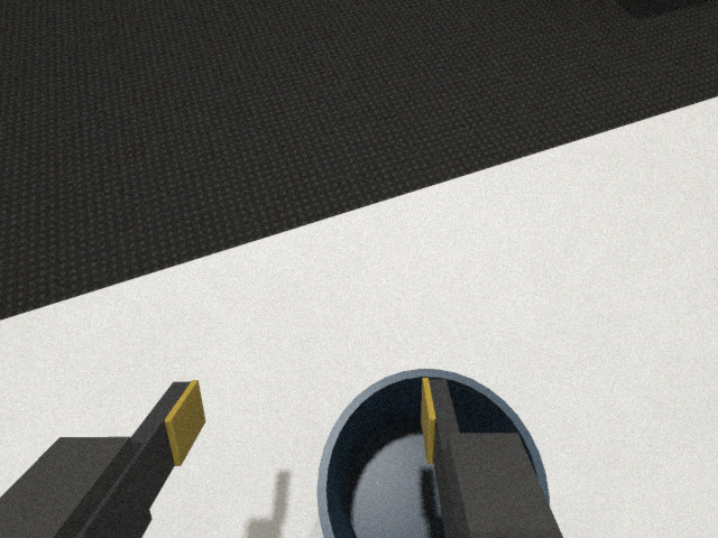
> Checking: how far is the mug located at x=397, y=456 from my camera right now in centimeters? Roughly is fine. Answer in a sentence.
Measured from the camera, the mug located at x=397, y=456 is 22 cm away.
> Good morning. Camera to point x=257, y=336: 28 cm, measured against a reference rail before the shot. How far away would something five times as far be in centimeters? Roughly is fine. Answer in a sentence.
That comes to 140 cm.
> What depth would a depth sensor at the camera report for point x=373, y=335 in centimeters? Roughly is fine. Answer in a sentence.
Point x=373, y=335 sits 28 cm from the camera.
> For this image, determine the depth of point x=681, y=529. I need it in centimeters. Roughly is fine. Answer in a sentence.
Measured from the camera, point x=681, y=529 is 21 cm away.
